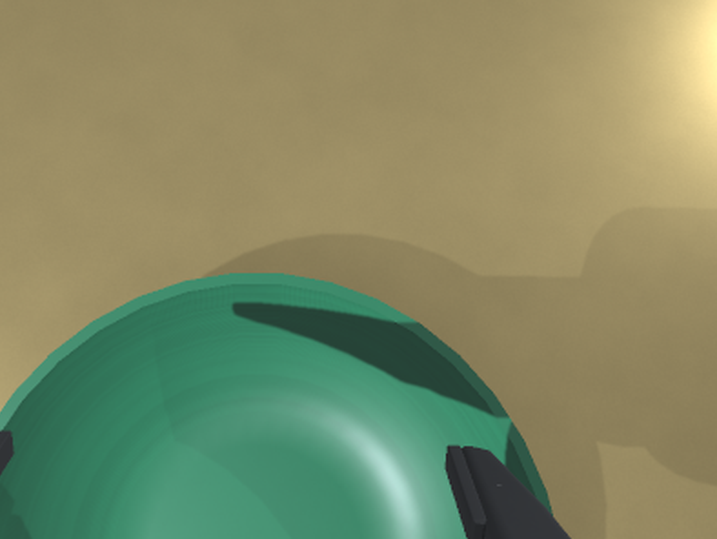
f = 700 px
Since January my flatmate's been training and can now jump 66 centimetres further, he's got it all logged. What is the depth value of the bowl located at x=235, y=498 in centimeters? Depth: 19.8 centimetres.
